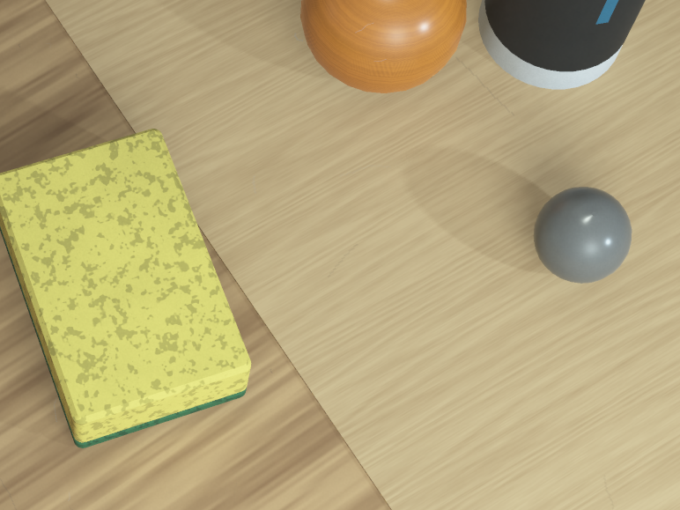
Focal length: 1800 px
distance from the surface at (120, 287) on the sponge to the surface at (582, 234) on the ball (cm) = 18
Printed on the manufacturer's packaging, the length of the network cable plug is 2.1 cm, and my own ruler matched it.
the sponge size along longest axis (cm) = 11
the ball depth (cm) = 70
